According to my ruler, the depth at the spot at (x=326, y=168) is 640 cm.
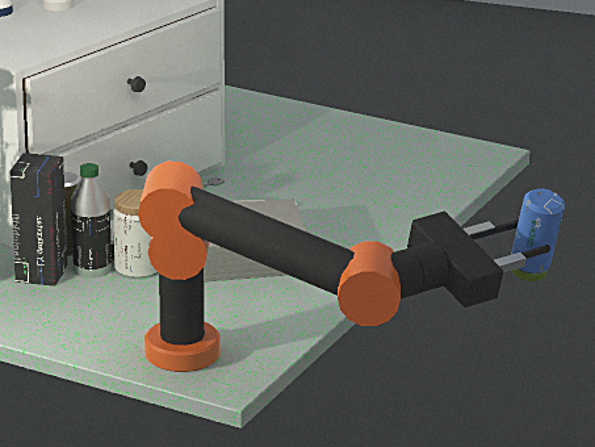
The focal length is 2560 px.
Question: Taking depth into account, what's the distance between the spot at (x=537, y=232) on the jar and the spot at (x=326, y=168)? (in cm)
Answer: 119

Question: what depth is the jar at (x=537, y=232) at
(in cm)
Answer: 530

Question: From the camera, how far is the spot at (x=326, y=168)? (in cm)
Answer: 640

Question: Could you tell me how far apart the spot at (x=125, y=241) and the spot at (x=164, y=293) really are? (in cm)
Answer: 41

